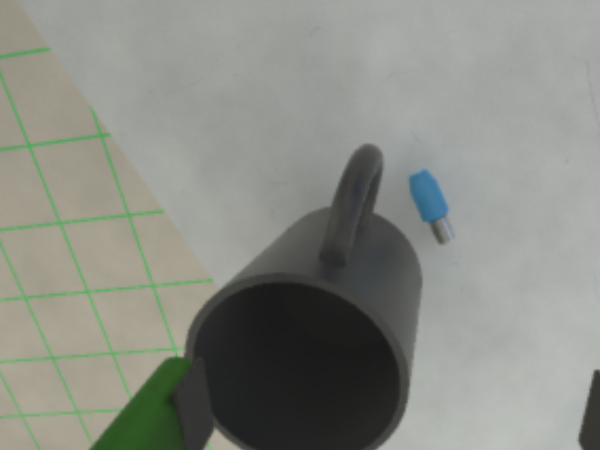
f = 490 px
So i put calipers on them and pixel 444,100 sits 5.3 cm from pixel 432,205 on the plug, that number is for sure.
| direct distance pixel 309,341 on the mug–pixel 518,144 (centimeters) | 16.3 |
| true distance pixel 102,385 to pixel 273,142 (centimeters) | 21.7 |
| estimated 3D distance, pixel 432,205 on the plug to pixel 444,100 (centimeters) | 5.3 |
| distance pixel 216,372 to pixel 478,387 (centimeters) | 16.6 |
